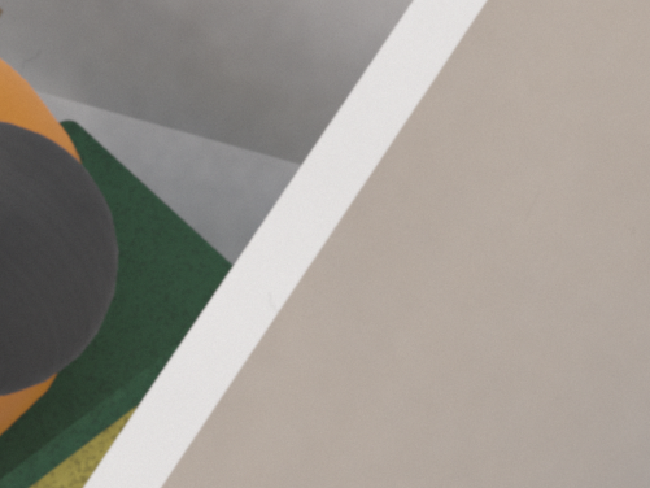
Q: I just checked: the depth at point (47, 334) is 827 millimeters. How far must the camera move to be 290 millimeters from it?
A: 537 millimeters
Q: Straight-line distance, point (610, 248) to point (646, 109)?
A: 23 millimeters
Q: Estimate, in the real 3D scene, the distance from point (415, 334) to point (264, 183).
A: 150 millimeters
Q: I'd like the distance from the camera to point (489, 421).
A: 854 millimeters
